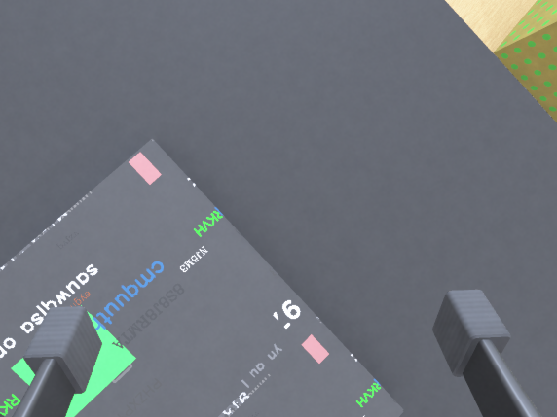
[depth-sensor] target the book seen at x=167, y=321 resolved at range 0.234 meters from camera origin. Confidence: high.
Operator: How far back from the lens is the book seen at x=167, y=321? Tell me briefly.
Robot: The distance from the camera to the book seen at x=167, y=321 is 0.234 meters.
